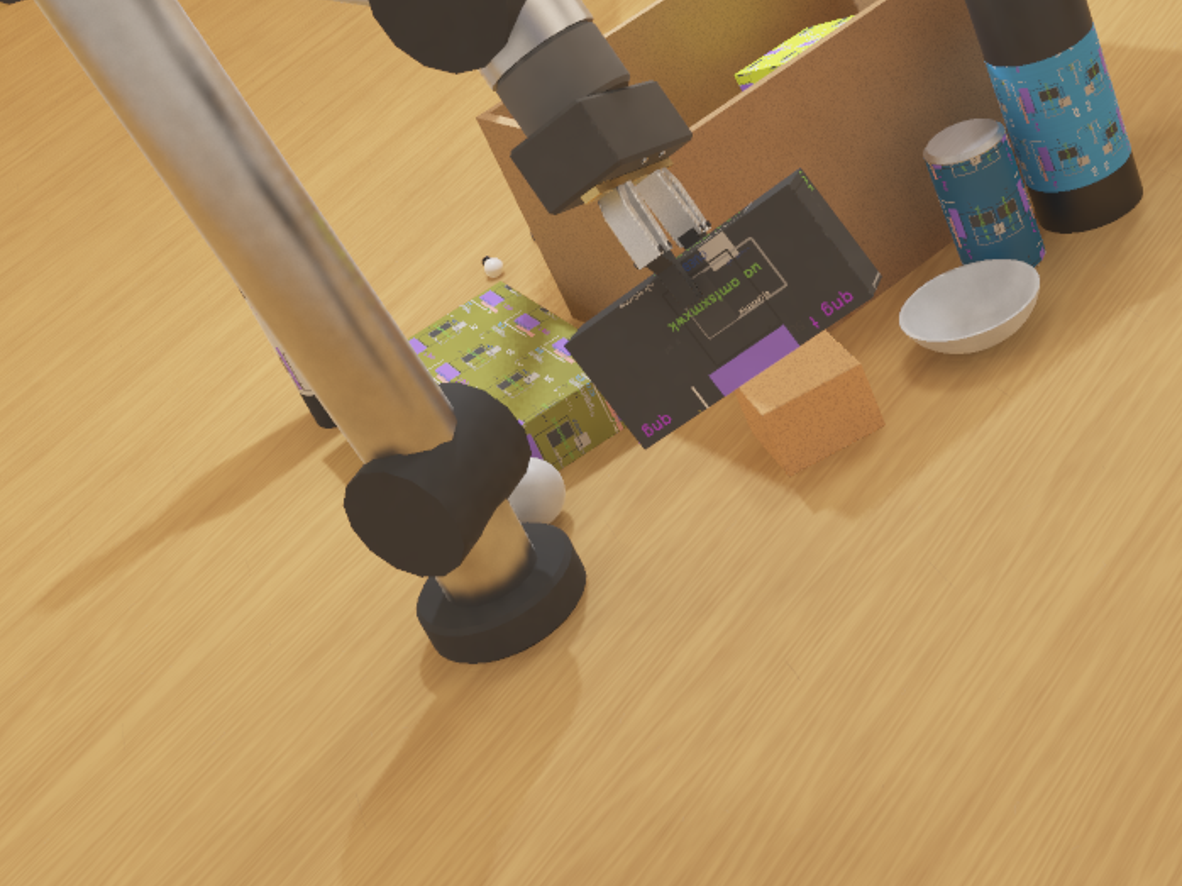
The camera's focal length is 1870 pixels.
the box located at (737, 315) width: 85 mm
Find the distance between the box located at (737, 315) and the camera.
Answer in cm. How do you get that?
True size ≈ 8.5 cm (from the question)
Edge pixels: (681, 253), (764, 368)
Size in pixels = √((764 − 681)² + (368 − 253)²) = 142 px
Depth = focal length × true size / size in pixels = 1870 × 8.5 / 142 = 111.9 cm
